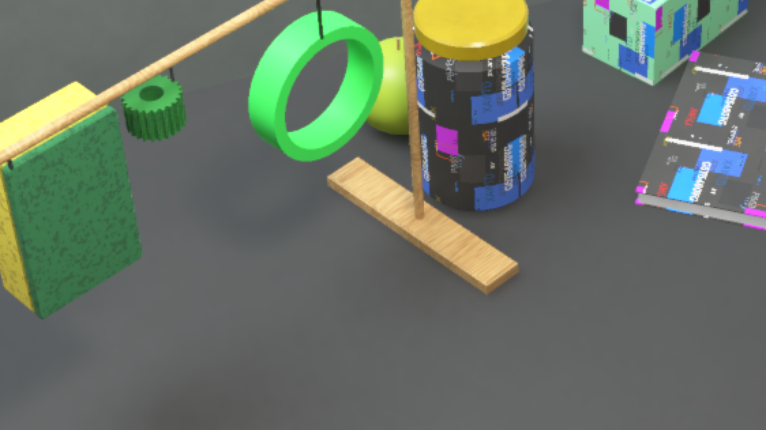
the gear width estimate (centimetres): 3.3
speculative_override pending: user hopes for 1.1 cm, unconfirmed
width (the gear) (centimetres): 3.3
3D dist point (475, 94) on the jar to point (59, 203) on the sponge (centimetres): 31.8
